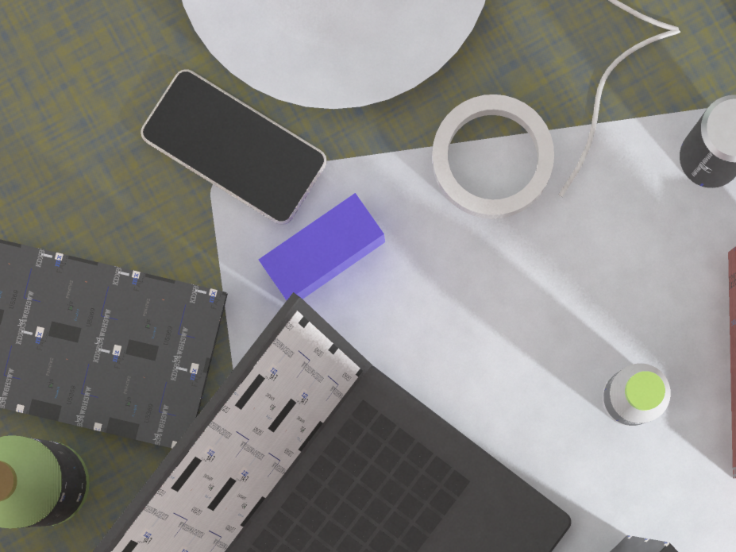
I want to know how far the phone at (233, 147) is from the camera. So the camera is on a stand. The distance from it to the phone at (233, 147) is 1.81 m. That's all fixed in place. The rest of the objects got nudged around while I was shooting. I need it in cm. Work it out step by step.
Distance from the camera ~ 181.0 cm (given)
Answer: 181.0 cm
